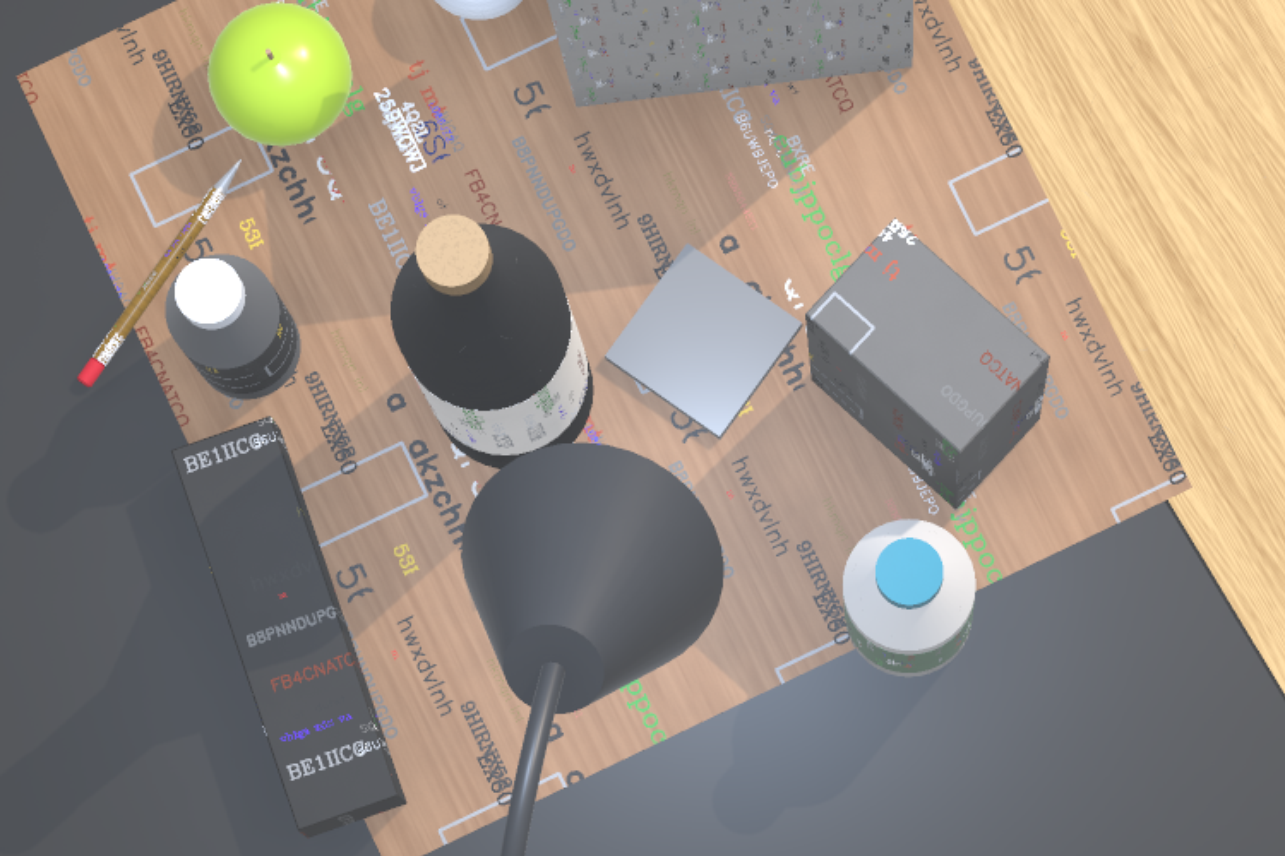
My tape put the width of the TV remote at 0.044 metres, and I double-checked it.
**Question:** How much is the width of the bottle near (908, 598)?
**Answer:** Around 0.06 metres, I'd say.

